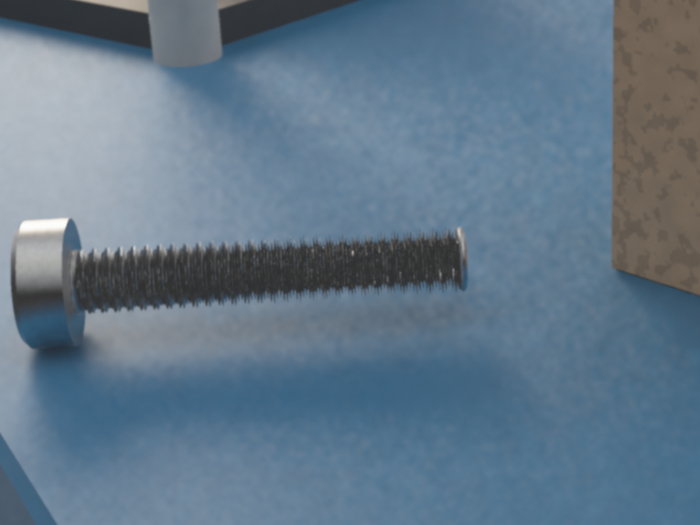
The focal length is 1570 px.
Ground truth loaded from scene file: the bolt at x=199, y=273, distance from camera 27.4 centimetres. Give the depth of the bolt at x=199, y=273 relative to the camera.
27.4 centimetres.
